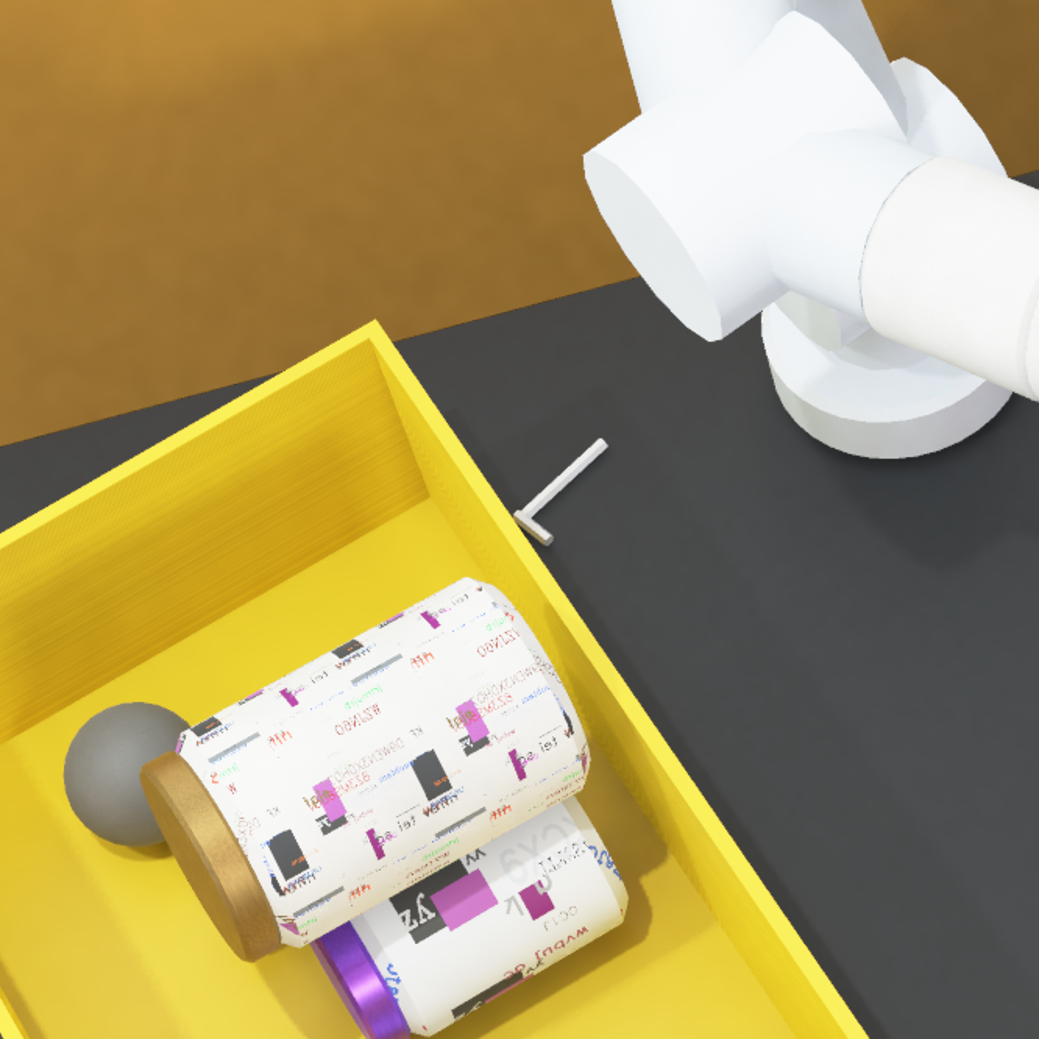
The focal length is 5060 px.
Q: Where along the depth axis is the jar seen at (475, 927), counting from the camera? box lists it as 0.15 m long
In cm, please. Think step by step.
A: True span ~ 15.0 cm, as given
Opposite edges: (346, 1002), (608, 855)
Apparent span = sqrt((608 - 346)**2 + (1002 - 855)**2) = 300 px
Depth = focal length * true span / apparent span = 5060 * 15.0 / 300 = 253.0 cm
